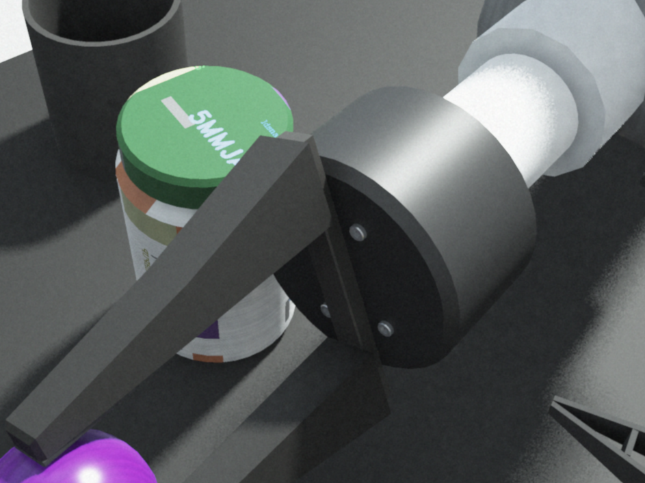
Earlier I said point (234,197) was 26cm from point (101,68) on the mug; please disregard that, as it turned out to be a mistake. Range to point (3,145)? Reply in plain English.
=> Maybe 46cm.
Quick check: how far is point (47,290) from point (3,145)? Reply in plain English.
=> About 10cm.
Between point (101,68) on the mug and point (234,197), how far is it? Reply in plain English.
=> roughly 19.6cm
